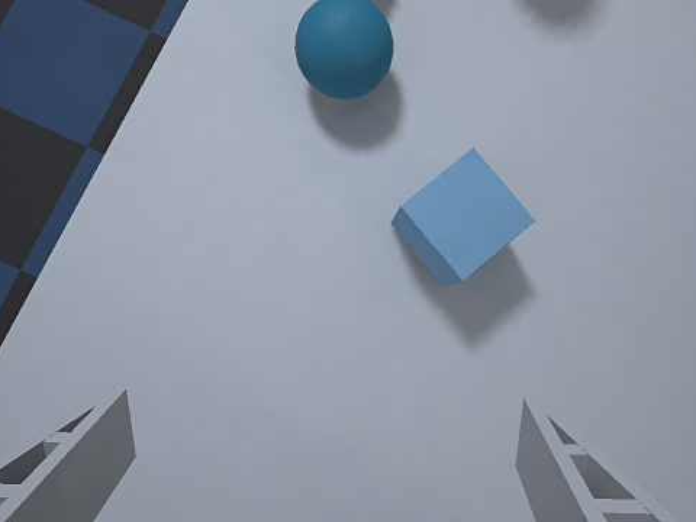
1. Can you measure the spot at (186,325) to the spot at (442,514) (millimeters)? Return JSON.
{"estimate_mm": 131}
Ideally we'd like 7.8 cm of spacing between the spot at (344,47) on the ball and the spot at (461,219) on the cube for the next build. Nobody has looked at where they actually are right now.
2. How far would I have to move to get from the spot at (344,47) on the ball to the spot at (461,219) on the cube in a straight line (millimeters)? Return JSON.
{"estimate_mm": 77}
